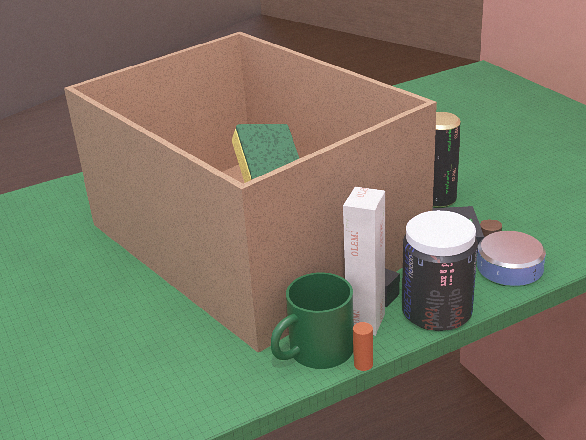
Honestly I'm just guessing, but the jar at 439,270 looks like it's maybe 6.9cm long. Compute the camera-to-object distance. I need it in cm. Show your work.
True size ≈ 14.1 cm
Opposite edges: (438, 330), (440, 211)
Size in the image = √((440 − 438)² + (330 − 211)²) = 119 px
Focal length ≈ 820 px
Distance = focal length × true size / size in the image = 820 × 14.1 / 119 = 97.2 cm
